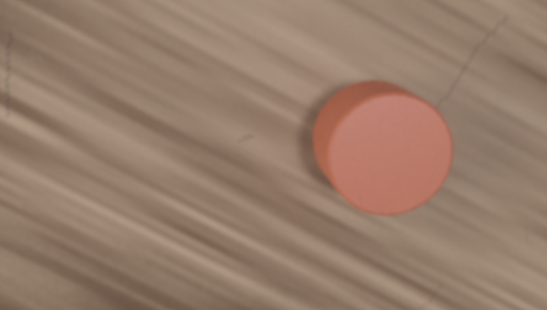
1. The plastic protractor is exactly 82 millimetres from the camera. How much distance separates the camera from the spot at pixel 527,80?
227 millimetres from the camera.
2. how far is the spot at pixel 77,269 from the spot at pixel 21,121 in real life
They're about 39 millimetres apart.
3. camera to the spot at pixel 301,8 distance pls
217 millimetres, roughly.
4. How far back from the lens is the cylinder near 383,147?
The camera is 204 millimetres from the cylinder near 383,147.
